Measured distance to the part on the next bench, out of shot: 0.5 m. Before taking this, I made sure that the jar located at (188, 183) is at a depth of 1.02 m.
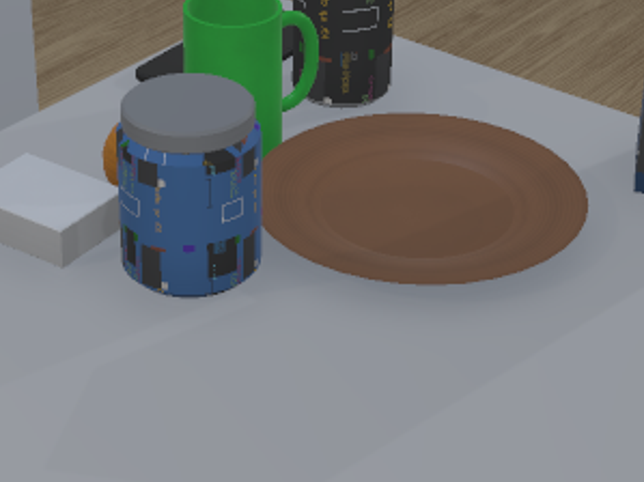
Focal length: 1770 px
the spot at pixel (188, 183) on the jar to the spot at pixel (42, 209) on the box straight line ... 0.13 m.
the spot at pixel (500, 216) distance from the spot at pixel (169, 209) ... 0.24 m.
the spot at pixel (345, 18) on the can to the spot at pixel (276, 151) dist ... 0.12 m.
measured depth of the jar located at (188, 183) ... 1.02 m.
